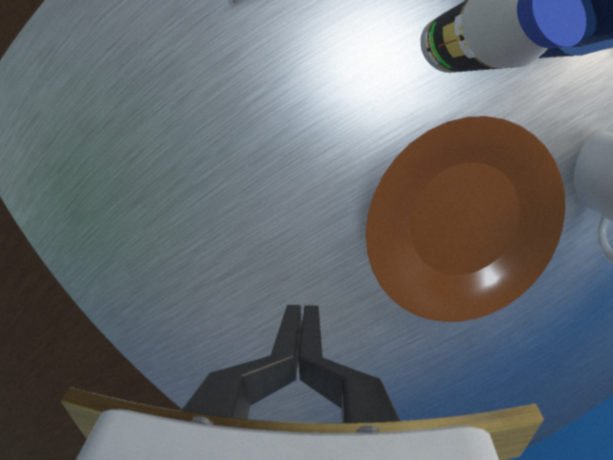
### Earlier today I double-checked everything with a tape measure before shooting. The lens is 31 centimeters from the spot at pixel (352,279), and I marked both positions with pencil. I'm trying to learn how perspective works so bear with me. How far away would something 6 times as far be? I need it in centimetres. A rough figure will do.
186

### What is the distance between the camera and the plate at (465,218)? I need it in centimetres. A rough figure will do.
28

